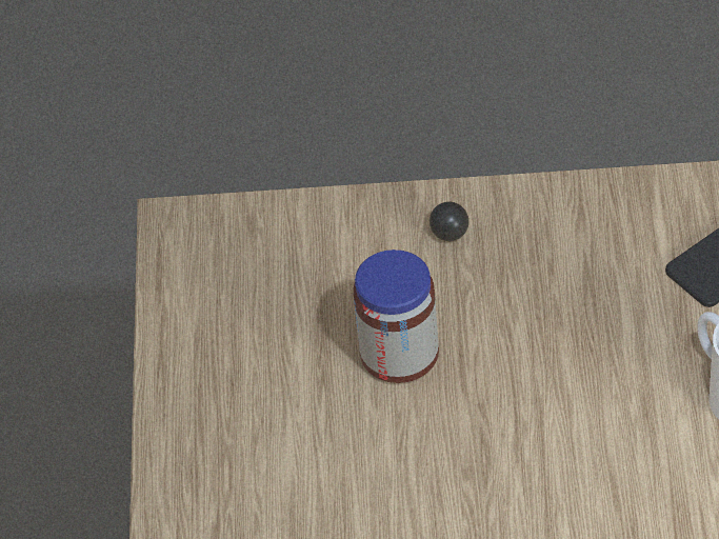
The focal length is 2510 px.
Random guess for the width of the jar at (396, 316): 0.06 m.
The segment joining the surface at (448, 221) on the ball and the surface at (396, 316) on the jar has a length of 0.21 m.
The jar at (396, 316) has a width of 0.08 m.
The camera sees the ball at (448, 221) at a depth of 2.67 m.
